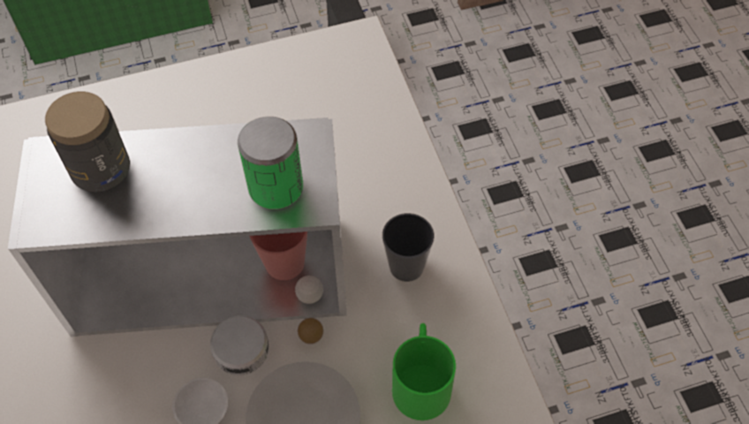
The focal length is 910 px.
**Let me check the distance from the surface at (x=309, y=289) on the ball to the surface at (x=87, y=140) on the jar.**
16.4in

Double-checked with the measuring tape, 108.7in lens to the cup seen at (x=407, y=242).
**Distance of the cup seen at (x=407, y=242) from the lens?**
108.7in

